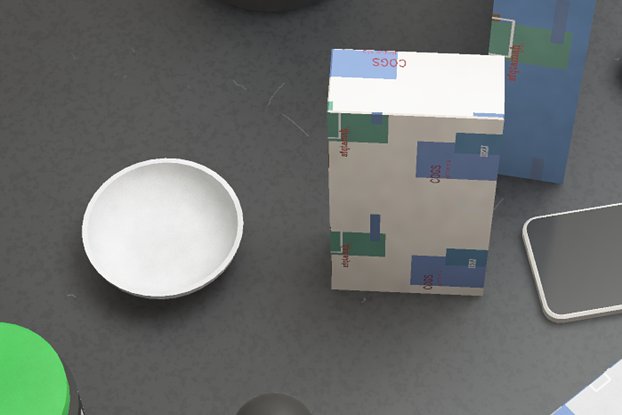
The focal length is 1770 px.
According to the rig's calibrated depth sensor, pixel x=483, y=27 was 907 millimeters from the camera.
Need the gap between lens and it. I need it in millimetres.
907

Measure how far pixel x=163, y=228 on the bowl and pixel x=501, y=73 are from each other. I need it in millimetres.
208

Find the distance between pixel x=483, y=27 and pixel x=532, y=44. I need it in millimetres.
142

